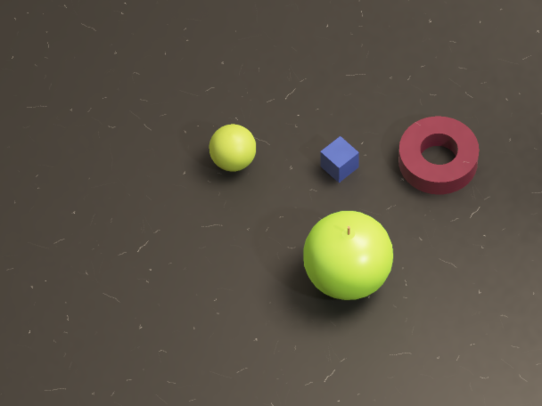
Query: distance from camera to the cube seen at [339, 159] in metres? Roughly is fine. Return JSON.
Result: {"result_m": 1.9}
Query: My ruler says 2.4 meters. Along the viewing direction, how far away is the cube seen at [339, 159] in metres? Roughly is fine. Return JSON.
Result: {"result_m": 2.4}
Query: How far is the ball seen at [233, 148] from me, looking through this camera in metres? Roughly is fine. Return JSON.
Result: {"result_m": 2.4}
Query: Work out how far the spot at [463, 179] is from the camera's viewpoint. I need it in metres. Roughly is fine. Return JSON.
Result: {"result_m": 2.4}
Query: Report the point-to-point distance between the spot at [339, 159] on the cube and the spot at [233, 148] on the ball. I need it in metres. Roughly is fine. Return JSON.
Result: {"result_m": 0.1}
